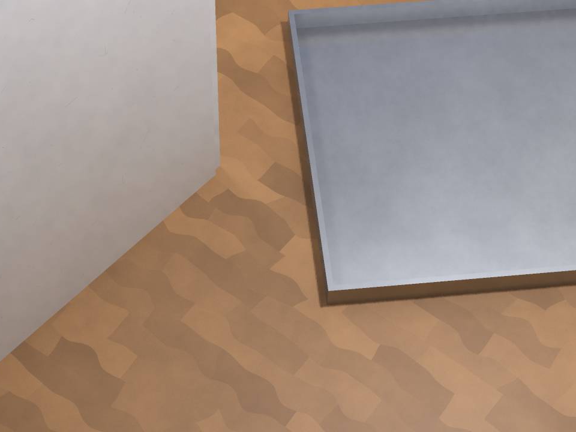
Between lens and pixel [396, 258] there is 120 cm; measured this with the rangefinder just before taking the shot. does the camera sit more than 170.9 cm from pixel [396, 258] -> no
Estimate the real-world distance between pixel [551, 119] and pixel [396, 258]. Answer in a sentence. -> Between pixel [551, 119] and pixel [396, 258], the distance is 20.9 cm.
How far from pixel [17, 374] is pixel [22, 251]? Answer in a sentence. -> Measured in 3D, the distance from pixel [22, 251] to pixel [17, 374] is 12.8 cm.
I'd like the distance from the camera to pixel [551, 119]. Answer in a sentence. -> Along the camera's viewing axis, pixel [551, 119] is 128.2 cm out.
